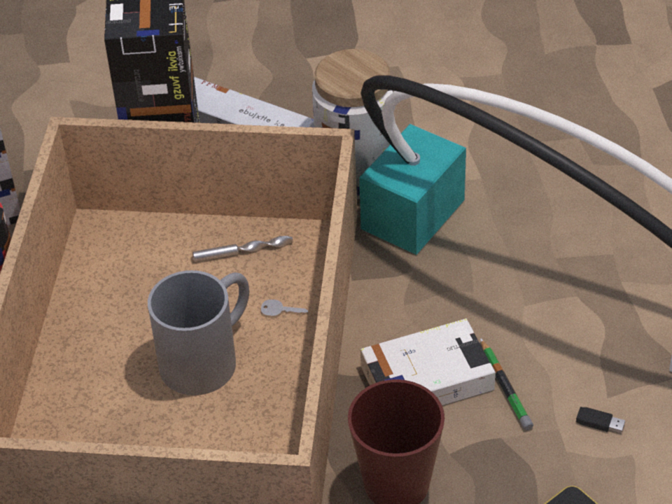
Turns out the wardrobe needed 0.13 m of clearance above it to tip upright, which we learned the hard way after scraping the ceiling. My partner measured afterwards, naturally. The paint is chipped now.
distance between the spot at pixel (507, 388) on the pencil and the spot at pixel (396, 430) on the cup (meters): 0.13
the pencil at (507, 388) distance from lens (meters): 1.51
